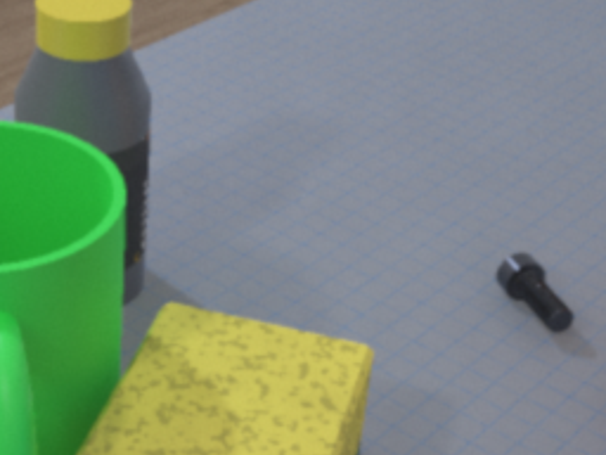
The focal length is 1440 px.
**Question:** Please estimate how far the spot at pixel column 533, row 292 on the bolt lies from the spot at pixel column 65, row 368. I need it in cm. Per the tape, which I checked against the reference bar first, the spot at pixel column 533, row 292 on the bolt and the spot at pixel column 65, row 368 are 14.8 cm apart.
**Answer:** 14.8 cm.

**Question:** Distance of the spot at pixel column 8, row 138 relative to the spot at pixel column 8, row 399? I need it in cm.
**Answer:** 8.2 cm.

